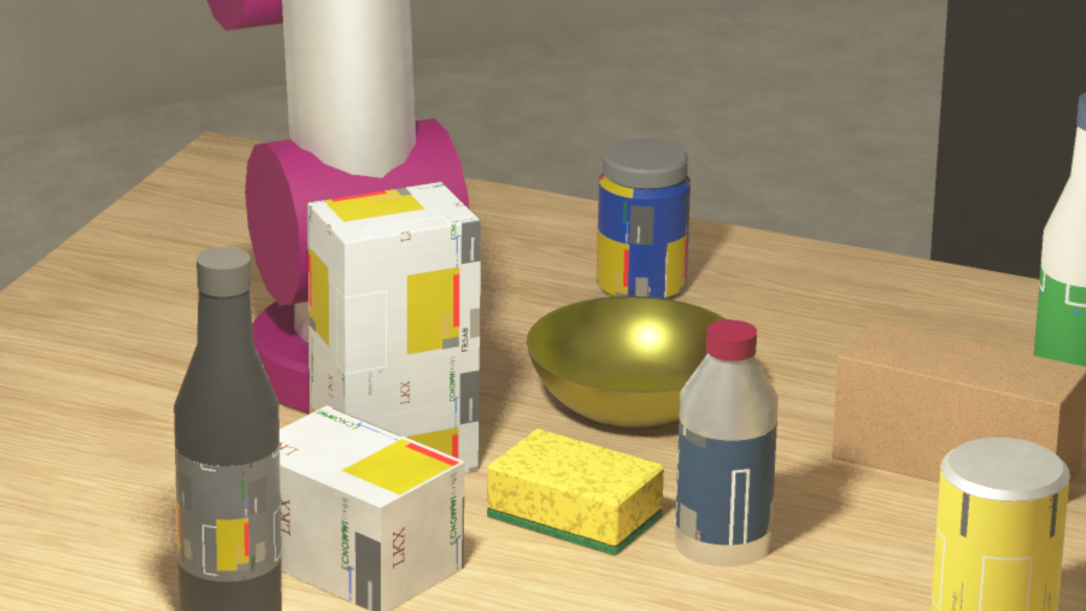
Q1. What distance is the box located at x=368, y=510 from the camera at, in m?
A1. 2.15m.

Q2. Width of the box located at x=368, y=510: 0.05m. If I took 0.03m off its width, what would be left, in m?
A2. 0.02m.

